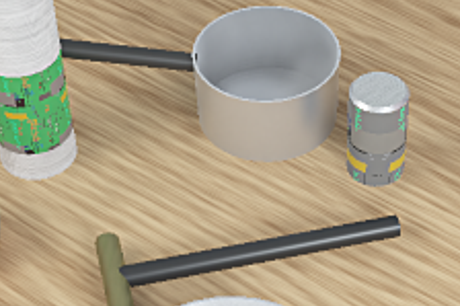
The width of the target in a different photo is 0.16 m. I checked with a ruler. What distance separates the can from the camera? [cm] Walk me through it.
Real size ≈ 6.3 cm
Edge pixels: (348, 129), (405, 129)
Size in the image = 405 - 348 = 57 px
Focal length ≈ 1400 px
Depth = focal length · real size / size in the image = 1400 · 6.3 / 57 = 154.7 cm
